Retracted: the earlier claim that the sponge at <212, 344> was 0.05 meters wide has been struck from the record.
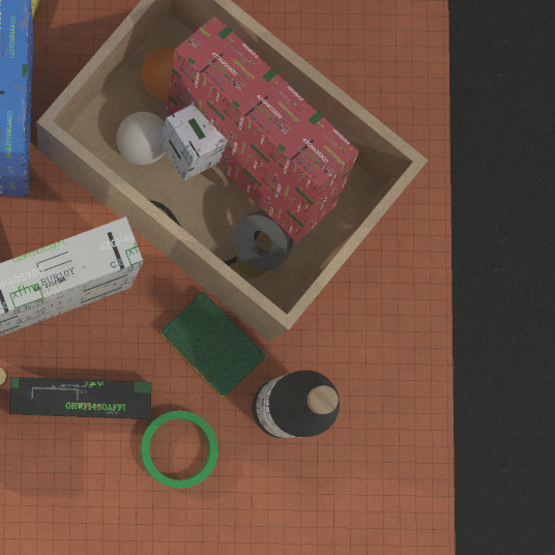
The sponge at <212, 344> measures 0.08 meters across.
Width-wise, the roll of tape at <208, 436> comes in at 0.09 meters.
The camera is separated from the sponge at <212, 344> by 1.95 meters.
